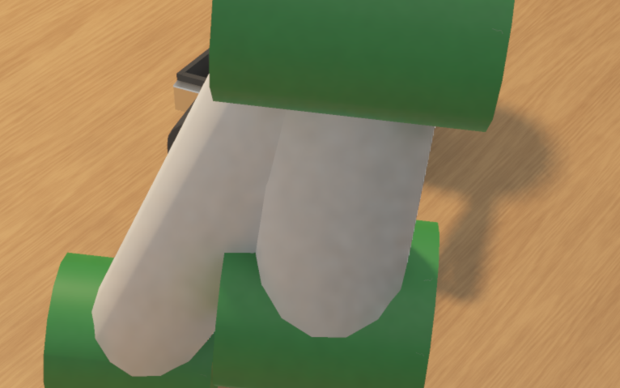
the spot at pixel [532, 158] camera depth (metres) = 0.906
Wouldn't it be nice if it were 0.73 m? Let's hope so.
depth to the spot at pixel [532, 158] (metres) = 0.906
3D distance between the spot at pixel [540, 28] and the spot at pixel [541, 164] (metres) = 0.147
